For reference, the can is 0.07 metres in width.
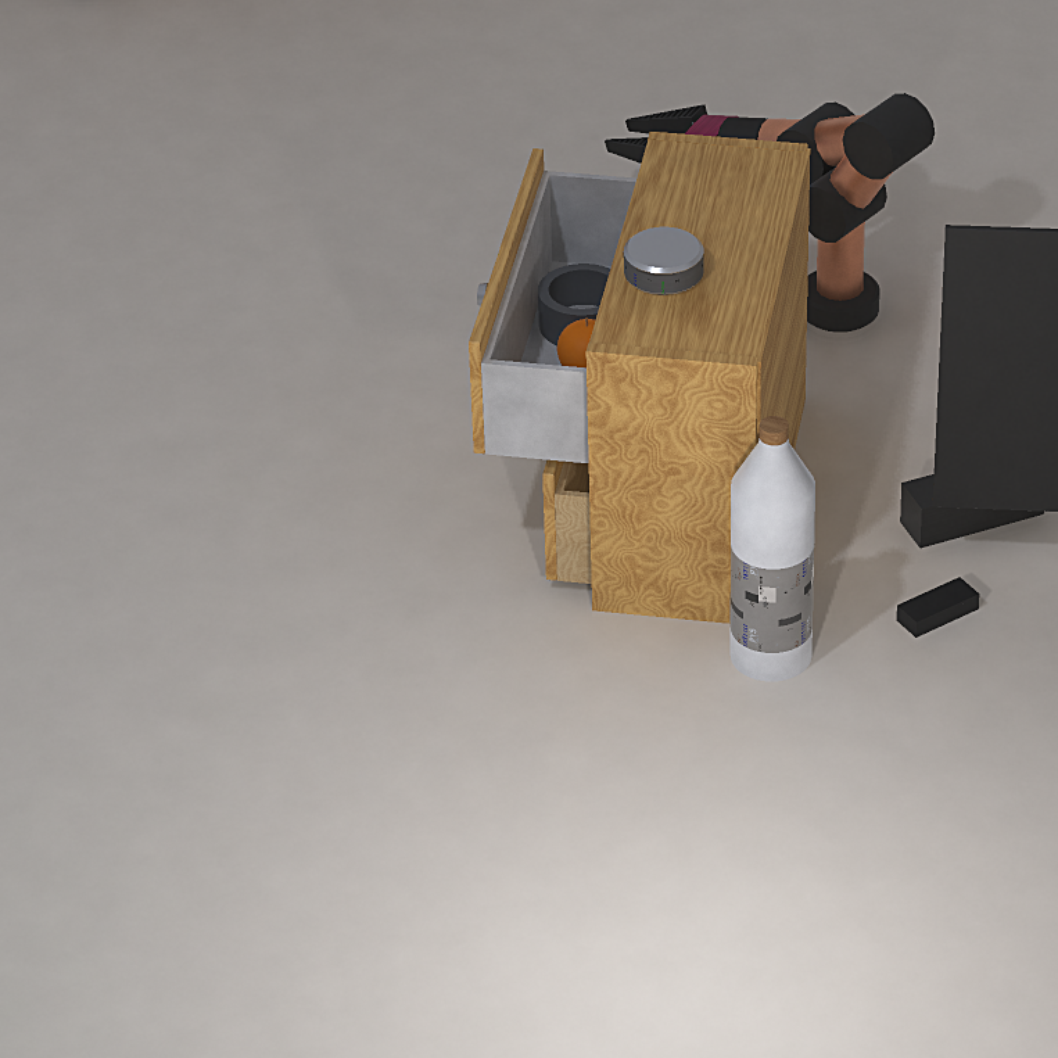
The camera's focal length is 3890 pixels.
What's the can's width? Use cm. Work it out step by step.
Actual size = 7.0 cm (given)
Answer: 7.0 cm
